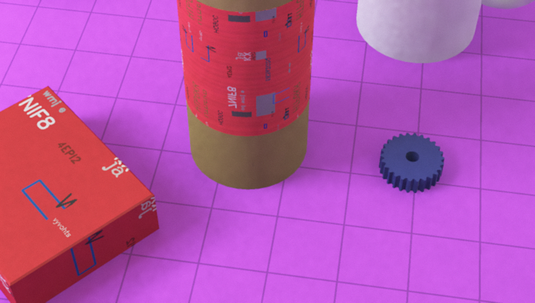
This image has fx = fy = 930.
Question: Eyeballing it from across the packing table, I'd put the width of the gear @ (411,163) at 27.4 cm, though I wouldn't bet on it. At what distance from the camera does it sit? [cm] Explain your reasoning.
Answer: True size ≈ 3.1 cm
Opposite edges: (379, 157), (442, 168)
Size in pixels = √((442 - 379)² + (168 - 157)²) = 64 px
Distance from the camera = focal length × true size / size in pixels = 930 × 3.1 / 64 = 45.0 cm
